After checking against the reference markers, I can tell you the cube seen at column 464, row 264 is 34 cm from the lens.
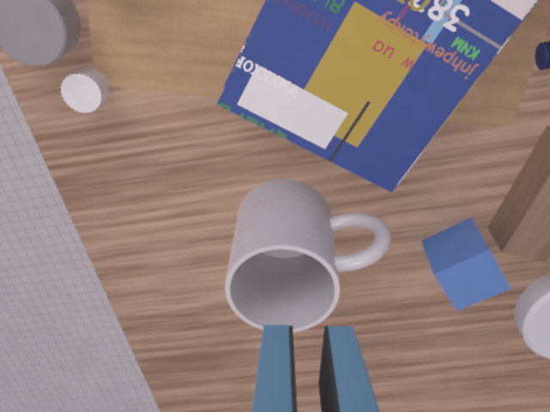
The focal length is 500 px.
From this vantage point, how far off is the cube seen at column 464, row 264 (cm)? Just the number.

34

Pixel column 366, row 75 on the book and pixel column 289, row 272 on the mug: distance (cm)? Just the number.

16

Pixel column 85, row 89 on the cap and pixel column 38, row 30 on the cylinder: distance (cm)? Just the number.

4

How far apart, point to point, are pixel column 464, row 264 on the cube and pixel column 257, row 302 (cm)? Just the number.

14

